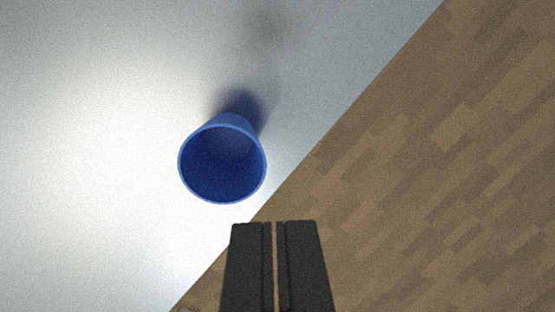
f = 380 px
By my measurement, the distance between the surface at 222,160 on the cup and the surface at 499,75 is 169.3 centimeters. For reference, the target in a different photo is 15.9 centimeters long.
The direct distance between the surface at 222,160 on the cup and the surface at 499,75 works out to 169.3 centimeters.
